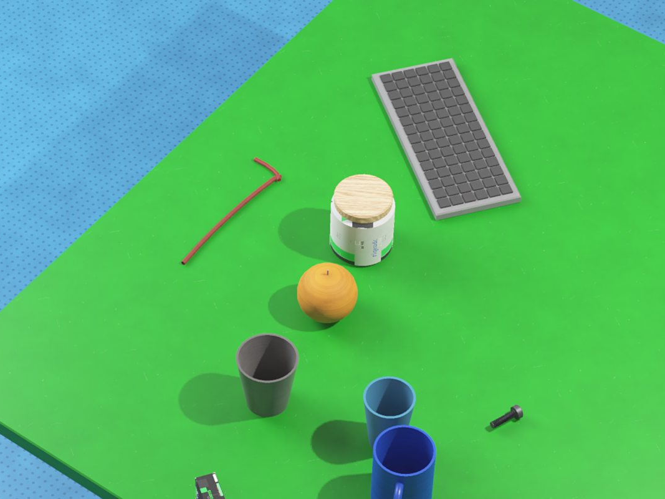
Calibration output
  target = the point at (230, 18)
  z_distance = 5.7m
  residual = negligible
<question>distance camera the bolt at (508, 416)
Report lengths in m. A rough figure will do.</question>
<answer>It's 3.9m away.</answer>
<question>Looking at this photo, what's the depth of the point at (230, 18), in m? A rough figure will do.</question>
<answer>The camera is 5.7m from the point at (230, 18).</answer>
